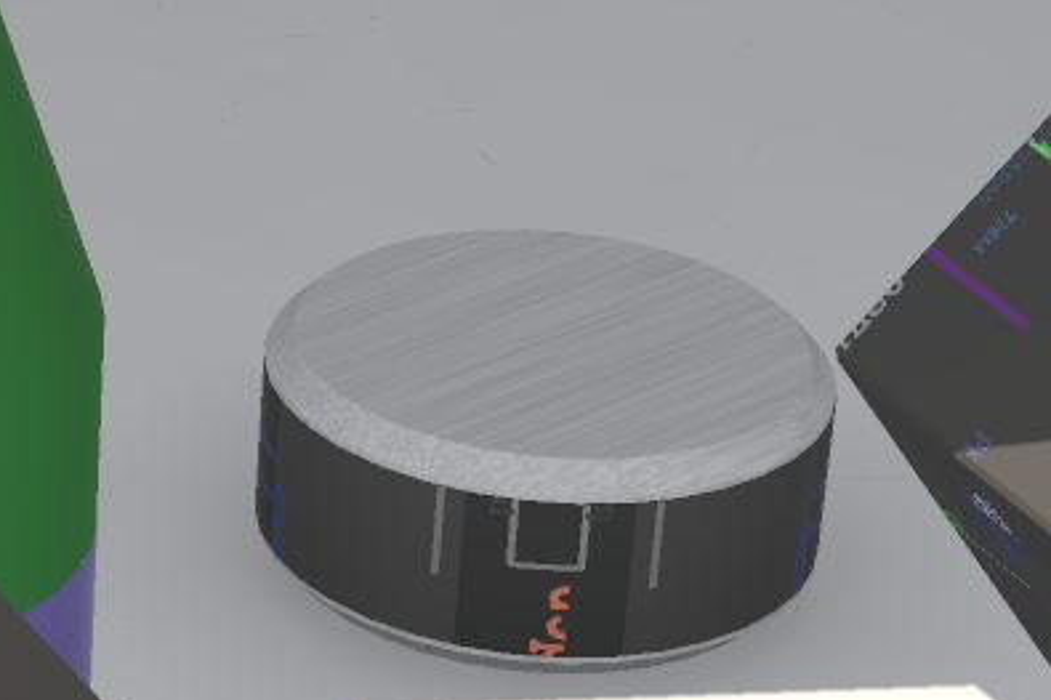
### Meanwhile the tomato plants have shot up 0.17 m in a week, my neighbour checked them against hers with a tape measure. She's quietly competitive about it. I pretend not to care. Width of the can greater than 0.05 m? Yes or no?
Yes.

